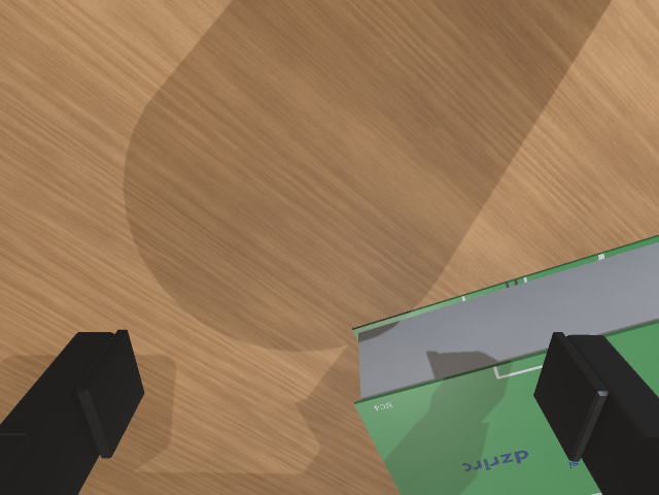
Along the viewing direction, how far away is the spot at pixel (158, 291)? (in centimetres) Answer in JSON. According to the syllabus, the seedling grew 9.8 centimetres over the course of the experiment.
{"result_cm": 14.8}
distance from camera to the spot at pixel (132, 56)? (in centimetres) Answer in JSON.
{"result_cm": 11.4}
